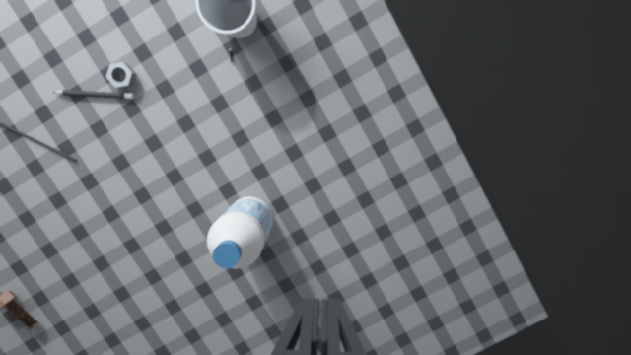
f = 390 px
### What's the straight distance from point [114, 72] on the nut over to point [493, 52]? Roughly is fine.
I'd say 127 centimeters.

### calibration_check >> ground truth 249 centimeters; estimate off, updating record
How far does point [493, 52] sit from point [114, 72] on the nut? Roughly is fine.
Straight line: 249 centimeters.

